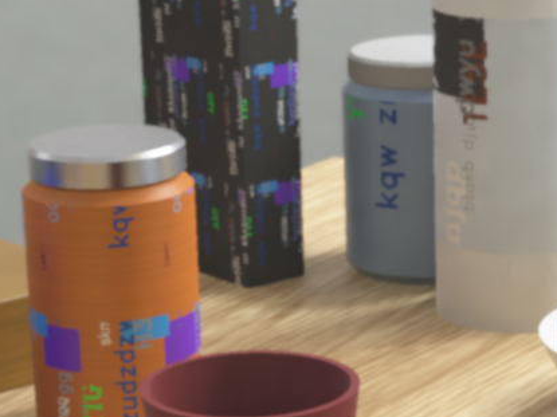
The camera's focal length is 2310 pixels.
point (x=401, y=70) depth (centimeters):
119.4
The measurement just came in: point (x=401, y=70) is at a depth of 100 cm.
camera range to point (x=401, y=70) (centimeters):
100
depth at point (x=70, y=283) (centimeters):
80.9
